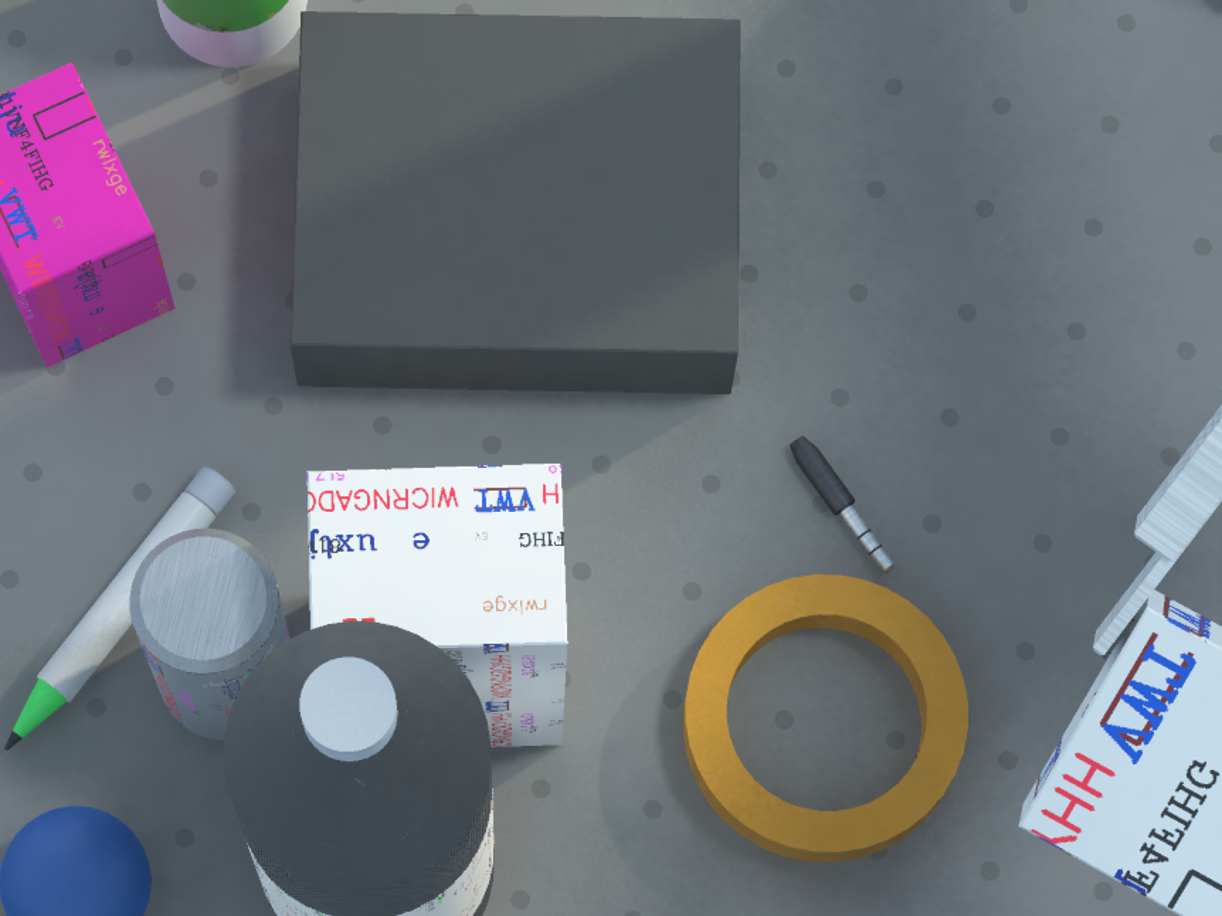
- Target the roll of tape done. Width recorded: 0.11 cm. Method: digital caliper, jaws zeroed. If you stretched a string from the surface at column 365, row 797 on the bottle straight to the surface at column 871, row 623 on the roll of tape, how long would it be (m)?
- Looks like 0.33 m.
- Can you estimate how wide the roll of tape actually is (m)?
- It looks closer to 0.11 m, so I'd double-check that 0.11 cm.
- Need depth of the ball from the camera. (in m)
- About 1.57 m.
